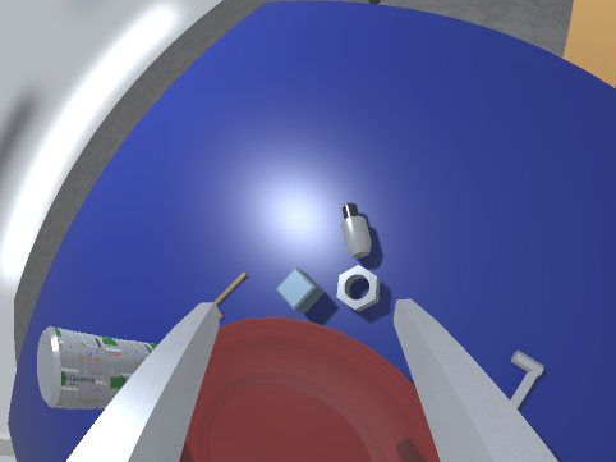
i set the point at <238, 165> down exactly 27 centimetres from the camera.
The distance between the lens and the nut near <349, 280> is 17.6 centimetres.
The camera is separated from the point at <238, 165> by 27 centimetres.
